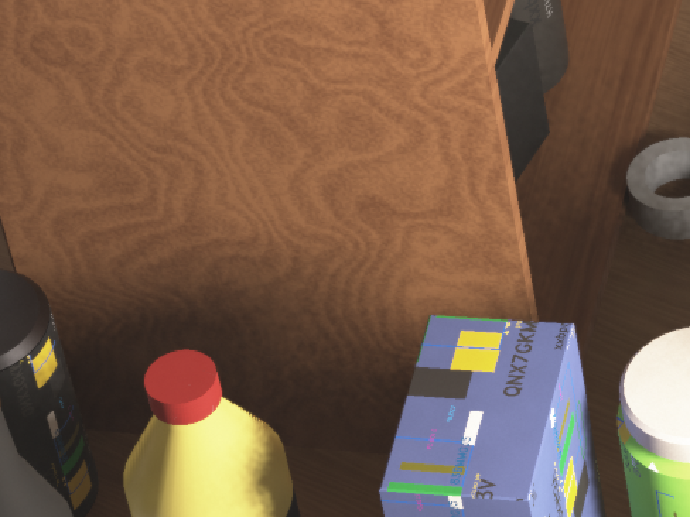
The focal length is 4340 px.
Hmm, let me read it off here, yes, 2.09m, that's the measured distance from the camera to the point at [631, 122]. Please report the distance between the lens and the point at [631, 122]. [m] 2.09
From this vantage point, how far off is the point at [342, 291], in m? 1.9
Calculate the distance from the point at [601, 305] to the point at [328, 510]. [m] 0.17
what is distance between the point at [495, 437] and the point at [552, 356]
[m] 0.05
